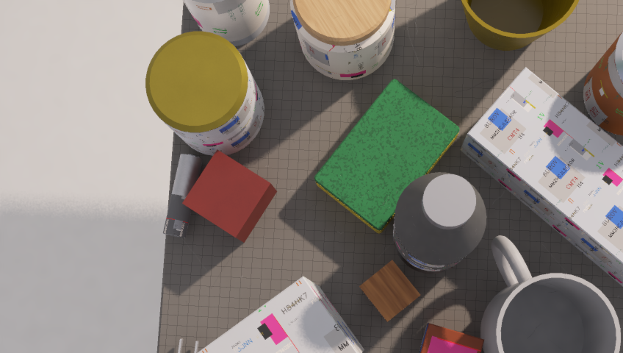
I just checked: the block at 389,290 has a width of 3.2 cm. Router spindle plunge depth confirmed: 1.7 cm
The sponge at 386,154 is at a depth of 80.4 cm.
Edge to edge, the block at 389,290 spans 3.2 cm.
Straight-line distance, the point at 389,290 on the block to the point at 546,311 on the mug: 13.1 cm.
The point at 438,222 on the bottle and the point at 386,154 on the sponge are 21.7 cm apart.
